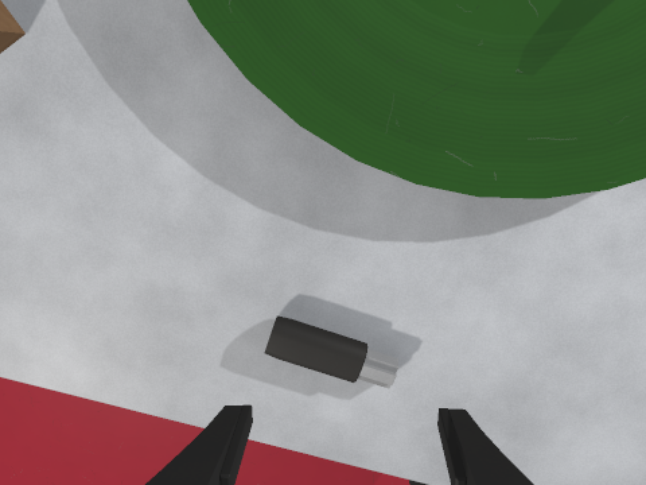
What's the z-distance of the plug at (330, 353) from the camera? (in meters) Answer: 0.216
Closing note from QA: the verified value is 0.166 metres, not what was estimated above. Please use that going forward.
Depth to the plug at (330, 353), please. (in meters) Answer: 0.166
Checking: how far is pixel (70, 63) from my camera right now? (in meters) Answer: 0.154
